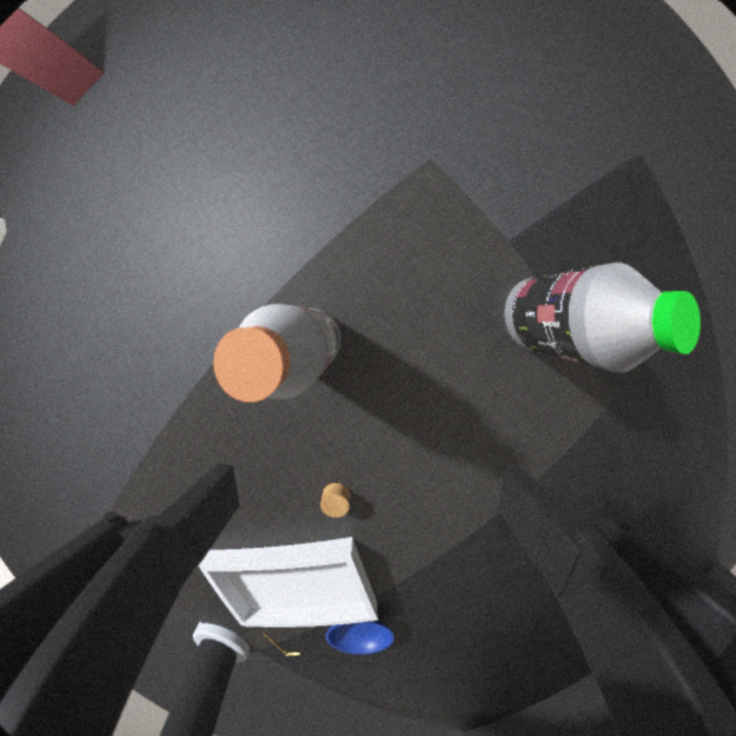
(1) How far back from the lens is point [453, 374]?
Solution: Depth: 26.4 cm.
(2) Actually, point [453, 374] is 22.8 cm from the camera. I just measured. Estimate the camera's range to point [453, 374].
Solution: 22.8 cm.
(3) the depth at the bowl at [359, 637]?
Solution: The camera is 27.3 cm from the bowl at [359, 637].
